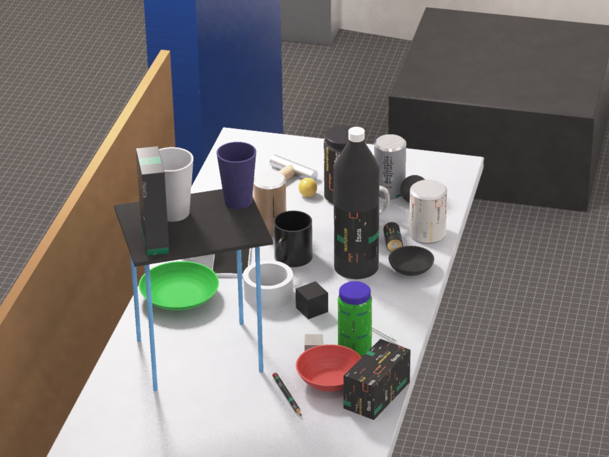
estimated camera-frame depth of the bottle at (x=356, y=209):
12.6 ft.
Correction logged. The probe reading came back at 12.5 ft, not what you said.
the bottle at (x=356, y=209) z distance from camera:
12.5 ft.
